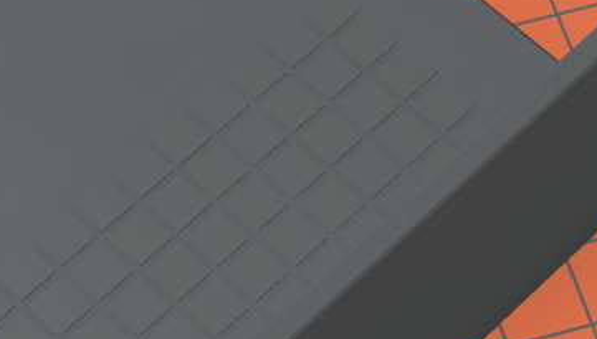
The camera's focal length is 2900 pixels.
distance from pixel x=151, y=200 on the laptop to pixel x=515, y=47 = 15 cm.
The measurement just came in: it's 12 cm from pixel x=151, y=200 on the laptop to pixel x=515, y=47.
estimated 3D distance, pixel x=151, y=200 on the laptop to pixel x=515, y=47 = 12 cm.
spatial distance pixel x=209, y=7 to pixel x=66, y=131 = 6 cm.
